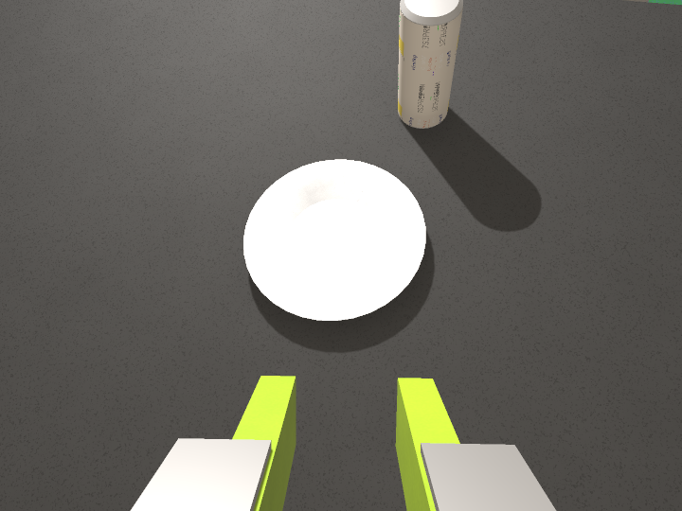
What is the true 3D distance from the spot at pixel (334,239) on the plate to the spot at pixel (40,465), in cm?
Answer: A straight line from the spot at pixel (334,239) on the plate to the spot at pixel (40,465) would be 31.1 centimeters long.
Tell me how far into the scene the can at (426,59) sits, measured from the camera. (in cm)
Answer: The can at (426,59) sits 43 centimeters from the camera.
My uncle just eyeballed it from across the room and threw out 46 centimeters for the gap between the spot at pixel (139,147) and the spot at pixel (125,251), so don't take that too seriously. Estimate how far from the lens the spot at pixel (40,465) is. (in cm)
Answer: Relative to the camera, the spot at pixel (40,465) sits at a depth of 39.7 centimeters.
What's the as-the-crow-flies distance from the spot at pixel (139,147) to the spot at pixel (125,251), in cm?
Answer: A straight line from the spot at pixel (139,147) to the spot at pixel (125,251) would be 13.1 centimeters long.
